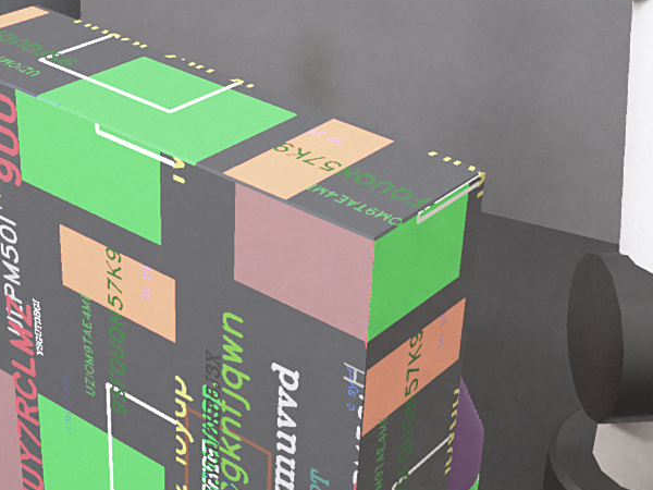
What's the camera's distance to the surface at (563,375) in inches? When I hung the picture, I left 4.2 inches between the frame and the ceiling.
Approximately 34.3 inches
